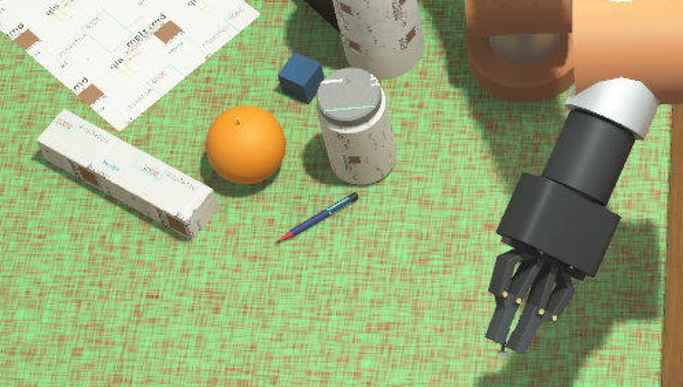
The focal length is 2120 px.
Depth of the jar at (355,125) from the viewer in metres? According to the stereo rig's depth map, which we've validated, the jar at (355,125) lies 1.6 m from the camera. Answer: 1.6
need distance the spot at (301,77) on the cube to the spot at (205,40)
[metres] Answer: 0.11
